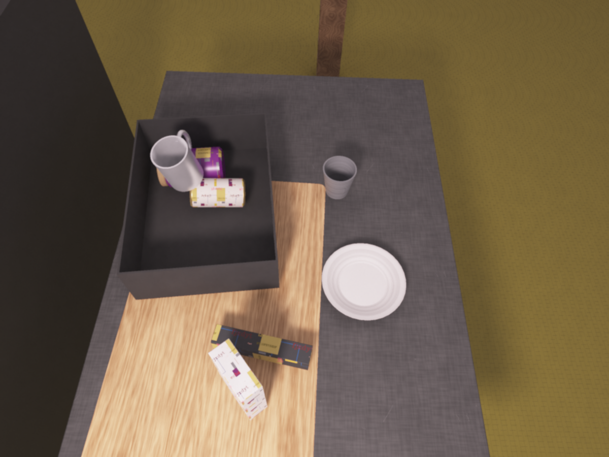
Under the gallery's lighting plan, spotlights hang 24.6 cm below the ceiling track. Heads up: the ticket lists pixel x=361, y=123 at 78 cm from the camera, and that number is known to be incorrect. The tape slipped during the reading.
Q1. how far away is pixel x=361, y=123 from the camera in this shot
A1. About 121.1 cm.

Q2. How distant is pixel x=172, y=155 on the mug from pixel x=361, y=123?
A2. About 52 cm.

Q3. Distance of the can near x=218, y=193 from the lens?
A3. About 99.1 cm.

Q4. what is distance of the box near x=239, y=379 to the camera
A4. About 68.1 cm.

